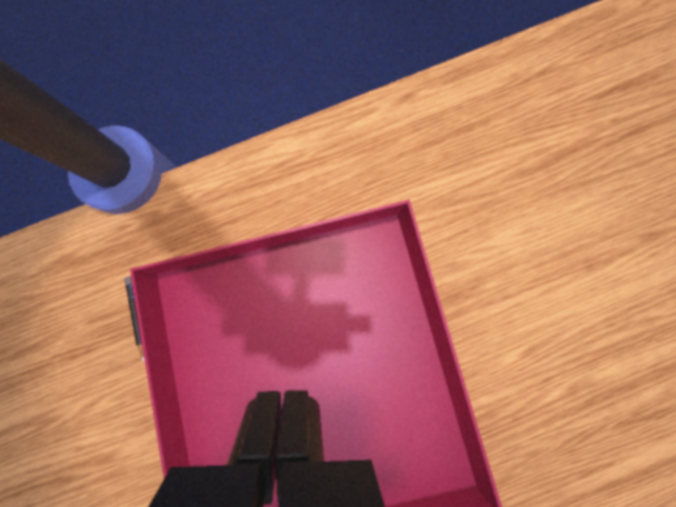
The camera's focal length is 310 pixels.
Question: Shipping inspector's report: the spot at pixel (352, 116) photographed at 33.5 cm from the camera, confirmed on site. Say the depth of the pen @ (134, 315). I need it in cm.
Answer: ~28.3 cm

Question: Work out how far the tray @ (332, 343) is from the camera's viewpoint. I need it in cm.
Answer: ~29.6 cm

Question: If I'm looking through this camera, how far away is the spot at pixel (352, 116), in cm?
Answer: 33.5 cm

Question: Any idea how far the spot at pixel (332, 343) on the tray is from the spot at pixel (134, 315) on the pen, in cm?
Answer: ~19.7 cm

